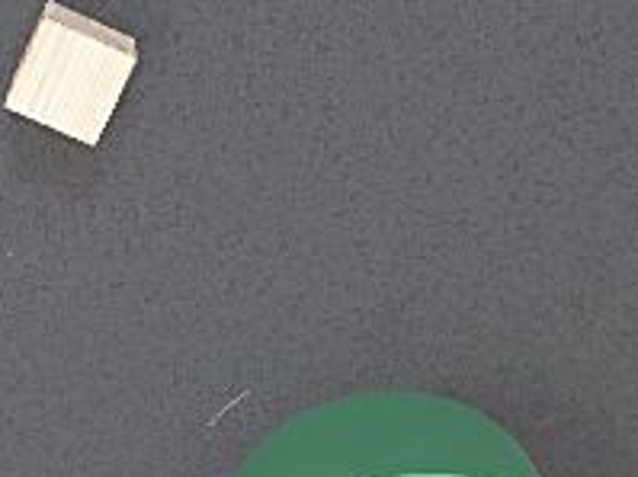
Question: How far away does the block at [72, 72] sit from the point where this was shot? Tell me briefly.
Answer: 32 centimeters.

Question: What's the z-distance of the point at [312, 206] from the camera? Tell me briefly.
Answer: Around 37.5 centimeters.

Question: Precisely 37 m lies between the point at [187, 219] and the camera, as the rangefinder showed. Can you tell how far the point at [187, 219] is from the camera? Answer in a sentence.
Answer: 37 m can't be right. It looks like about 37 centimeters.

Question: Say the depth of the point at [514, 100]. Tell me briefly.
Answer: 37.4 centimeters.

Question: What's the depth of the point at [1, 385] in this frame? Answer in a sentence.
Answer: It's roughly 38 centimeters from the lens.

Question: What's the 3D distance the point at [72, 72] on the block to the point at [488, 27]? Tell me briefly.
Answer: About 12.3 centimeters, straight-line.

